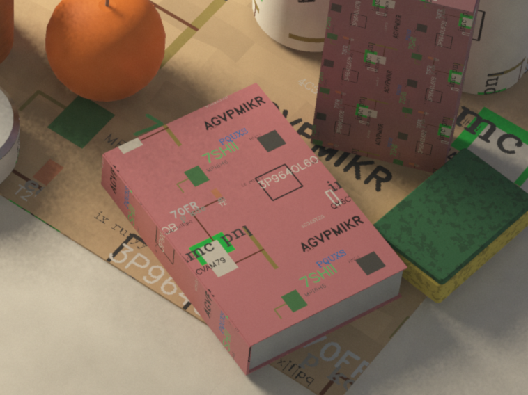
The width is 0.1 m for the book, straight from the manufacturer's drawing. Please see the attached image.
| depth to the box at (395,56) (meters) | 1.52 |
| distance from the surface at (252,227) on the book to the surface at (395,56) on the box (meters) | 0.11 |
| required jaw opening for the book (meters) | 0.1 |
